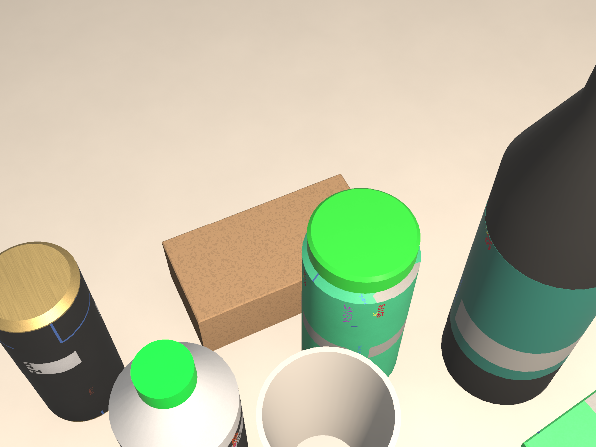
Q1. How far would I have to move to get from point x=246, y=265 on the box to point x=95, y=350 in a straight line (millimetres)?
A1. 112 mm

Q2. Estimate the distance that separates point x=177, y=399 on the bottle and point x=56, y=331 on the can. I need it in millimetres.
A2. 77 mm

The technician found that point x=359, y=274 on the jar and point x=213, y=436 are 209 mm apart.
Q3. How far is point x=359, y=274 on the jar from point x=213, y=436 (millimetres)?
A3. 209 mm

